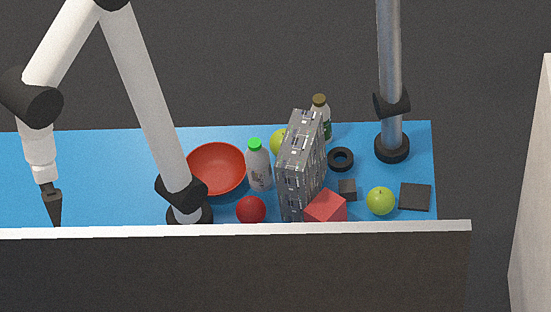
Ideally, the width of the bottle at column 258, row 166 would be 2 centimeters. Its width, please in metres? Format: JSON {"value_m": 0.05}
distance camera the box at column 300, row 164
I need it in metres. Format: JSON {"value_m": 2.15}
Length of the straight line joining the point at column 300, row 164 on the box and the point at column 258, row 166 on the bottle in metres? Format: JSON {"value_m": 0.16}
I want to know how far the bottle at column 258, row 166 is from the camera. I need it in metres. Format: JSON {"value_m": 2.28}
